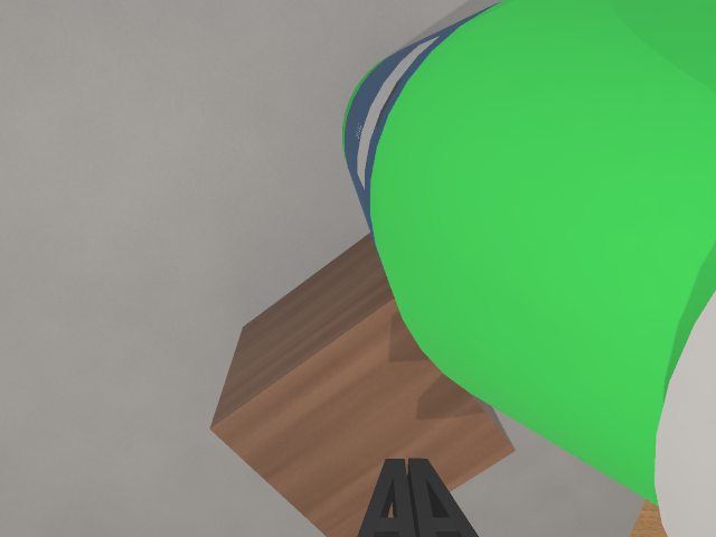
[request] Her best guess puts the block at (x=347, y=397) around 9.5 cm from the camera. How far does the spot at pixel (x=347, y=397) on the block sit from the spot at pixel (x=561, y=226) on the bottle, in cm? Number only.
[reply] 8.7
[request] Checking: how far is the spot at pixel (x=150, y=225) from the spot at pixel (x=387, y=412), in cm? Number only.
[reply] 8.6
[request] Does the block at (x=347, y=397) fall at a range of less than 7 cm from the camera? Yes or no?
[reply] No
